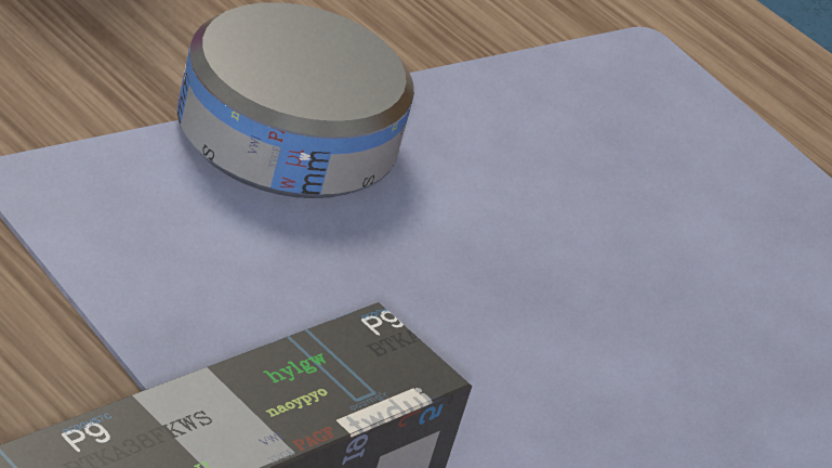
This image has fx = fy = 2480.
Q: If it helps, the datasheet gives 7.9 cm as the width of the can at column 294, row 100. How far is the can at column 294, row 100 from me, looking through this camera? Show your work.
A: True span = 7.9 cm (your figure)
Opposite edges: (184, 73), (403, 127)
Apparent span = √((403 − 184)² + (127 − 73)²) = 226 px
Depth = focal length × true span / apparent span = 2480 × 7.9 / 226 = 86.7 cm
